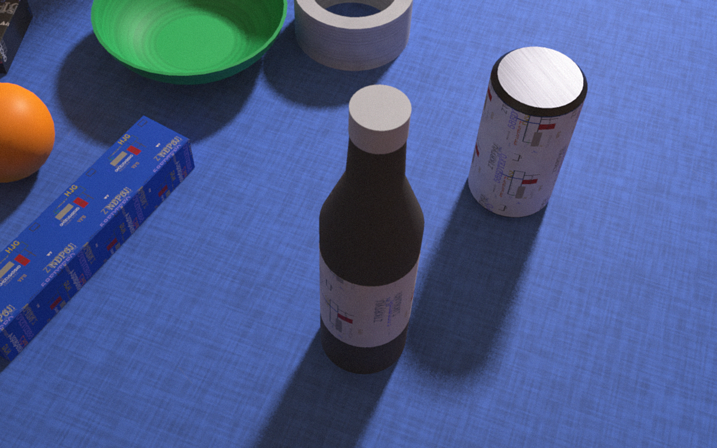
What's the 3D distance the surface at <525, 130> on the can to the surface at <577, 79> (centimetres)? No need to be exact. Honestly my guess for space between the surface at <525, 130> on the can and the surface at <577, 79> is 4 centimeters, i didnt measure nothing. roughly 5 centimeters
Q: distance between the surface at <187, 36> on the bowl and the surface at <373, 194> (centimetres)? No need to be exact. roughly 39 centimeters
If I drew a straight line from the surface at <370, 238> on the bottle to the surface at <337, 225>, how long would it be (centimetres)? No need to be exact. About 2 centimeters.
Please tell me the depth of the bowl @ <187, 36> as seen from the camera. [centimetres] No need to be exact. Roughly 76 centimeters from the viewpoint.
